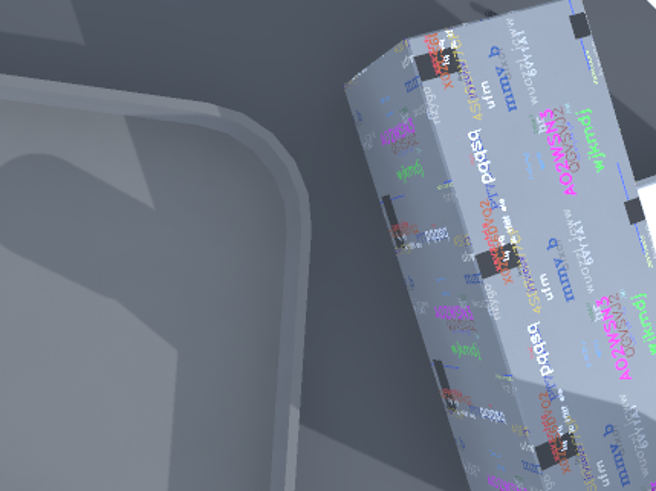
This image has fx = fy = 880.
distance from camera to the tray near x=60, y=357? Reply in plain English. 11.4 inches, roughly.
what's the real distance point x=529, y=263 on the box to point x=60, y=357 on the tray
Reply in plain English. Somewhere around 6.1 inches.
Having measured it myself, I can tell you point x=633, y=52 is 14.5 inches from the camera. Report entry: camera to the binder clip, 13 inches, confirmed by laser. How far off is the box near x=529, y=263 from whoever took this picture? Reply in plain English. 10.9 inches.
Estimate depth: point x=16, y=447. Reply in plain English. 11.2 inches.
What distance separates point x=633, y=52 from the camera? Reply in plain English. No need to estimate: it's 14.5 inches.
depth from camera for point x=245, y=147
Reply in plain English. That's 12.3 inches.
